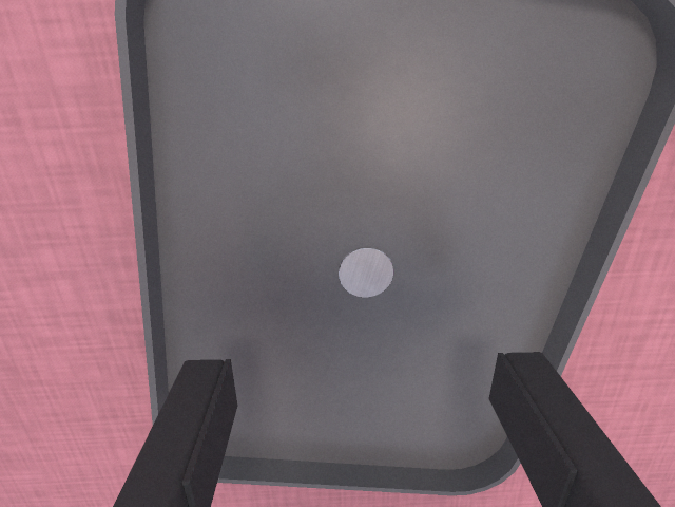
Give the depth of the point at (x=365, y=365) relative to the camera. 17.7cm
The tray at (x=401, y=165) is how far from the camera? 14.1cm
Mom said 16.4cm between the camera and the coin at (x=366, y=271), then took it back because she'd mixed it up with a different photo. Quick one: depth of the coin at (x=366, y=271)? 15.6cm
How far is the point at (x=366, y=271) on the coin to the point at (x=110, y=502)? 19.6cm
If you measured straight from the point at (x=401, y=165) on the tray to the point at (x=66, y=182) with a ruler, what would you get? 12.1cm
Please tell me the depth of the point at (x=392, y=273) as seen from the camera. 15.6cm
